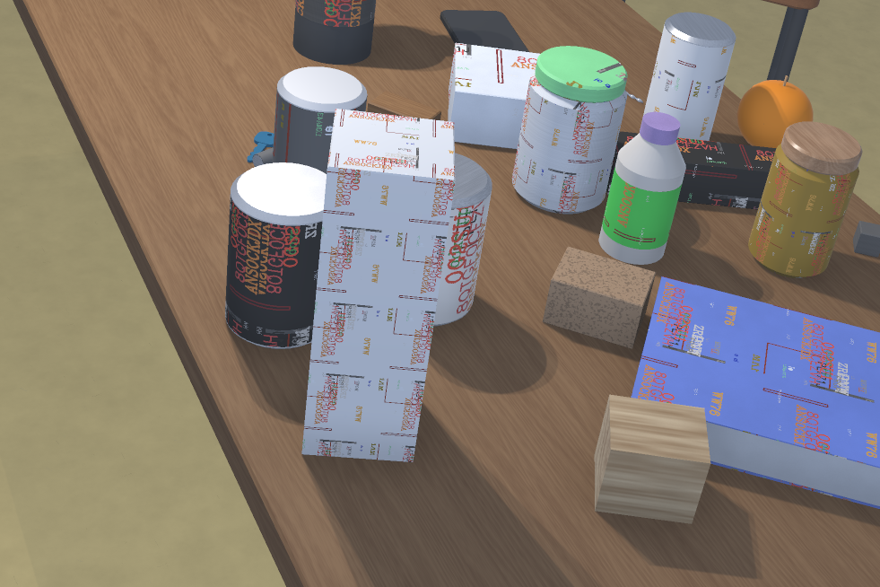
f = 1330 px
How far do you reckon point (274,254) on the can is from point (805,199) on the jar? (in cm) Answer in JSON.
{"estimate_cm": 42.7}
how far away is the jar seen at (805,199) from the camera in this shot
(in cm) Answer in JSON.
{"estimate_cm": 105.9}
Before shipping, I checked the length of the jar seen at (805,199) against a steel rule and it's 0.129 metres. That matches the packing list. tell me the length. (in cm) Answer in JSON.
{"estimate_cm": 12.9}
